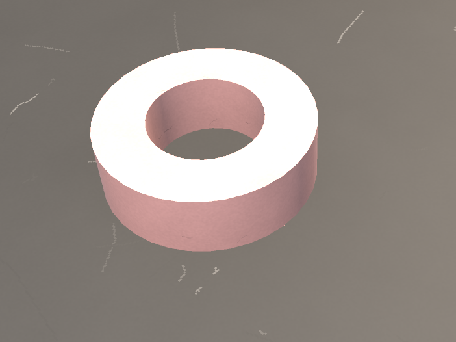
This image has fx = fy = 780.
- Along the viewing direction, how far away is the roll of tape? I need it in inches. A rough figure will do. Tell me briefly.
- Its depth is about 8 inches.
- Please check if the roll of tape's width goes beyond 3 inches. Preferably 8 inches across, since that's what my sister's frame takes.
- No
